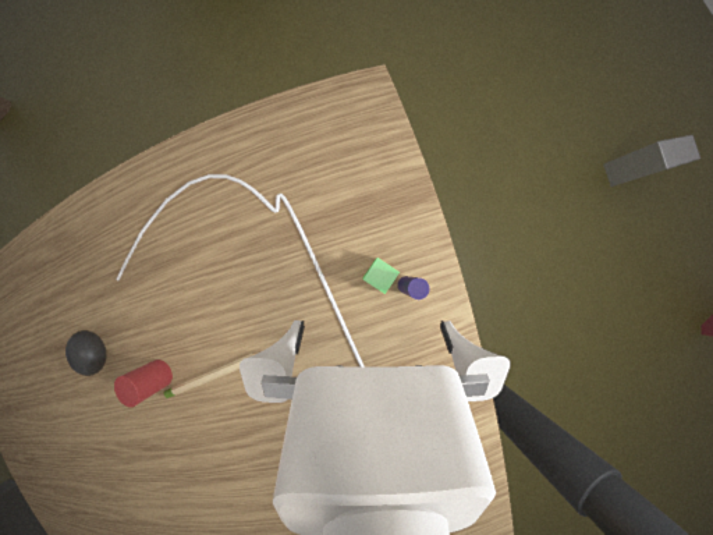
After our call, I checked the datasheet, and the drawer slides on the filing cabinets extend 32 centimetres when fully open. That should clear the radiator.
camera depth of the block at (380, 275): 30.2 centimetres
